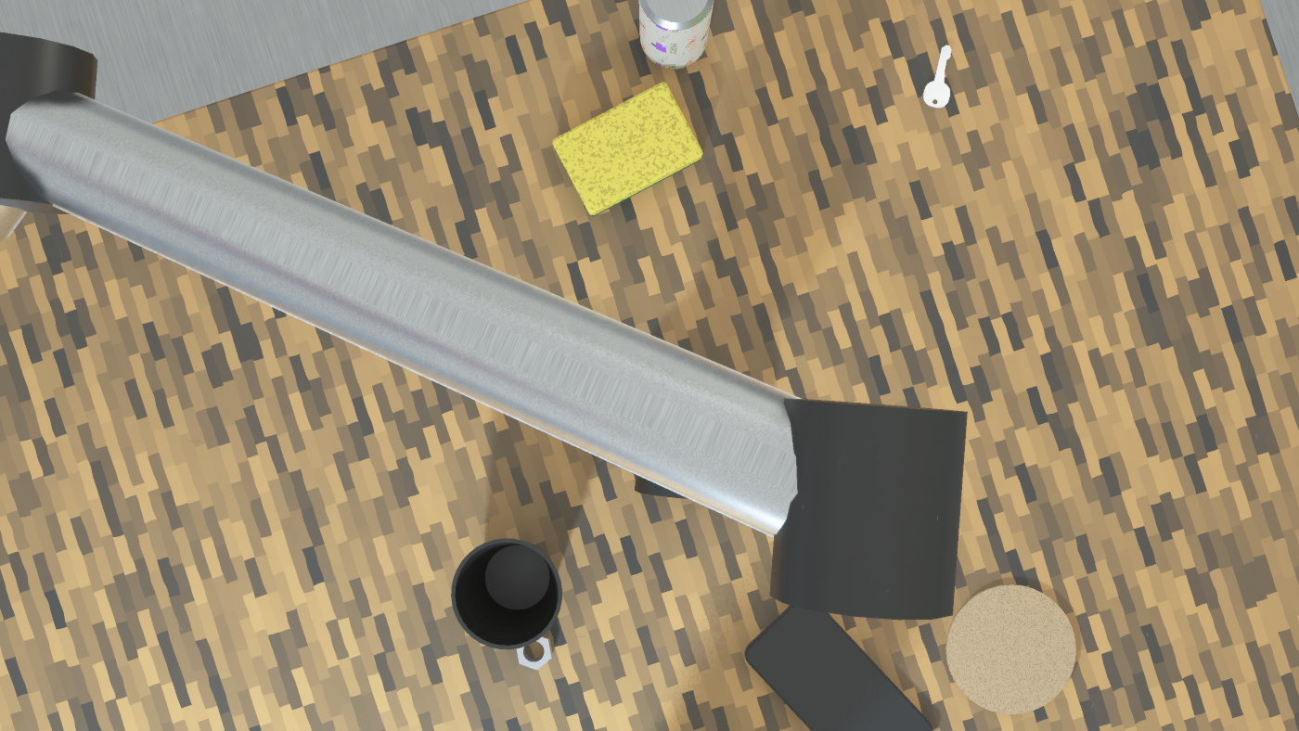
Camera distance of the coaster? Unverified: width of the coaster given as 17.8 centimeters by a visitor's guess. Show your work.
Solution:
Real size: about 10.2 cm
Edges: (964, 602), (1056, 694)
Apparent size = sqrt((1056 - 964)^2 + (694 - 602)^2) = 130 px
Focal length: about 1390 px
Depth = focal length * real size / apparent size = 1390 * 10.2 / 130 = 109.1 cm
